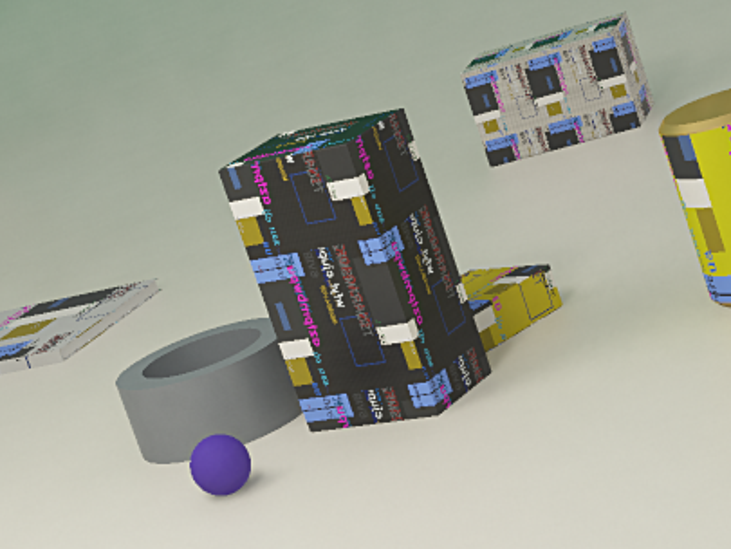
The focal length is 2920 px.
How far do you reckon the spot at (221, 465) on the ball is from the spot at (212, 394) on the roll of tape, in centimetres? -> ~11 cm
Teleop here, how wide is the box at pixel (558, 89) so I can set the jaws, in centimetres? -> ~8 cm
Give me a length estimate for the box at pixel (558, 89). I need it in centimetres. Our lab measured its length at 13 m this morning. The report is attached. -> I think there's been a mix-up: it looks like 13 cm, not 13 m.
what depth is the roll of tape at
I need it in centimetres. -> ~171 cm
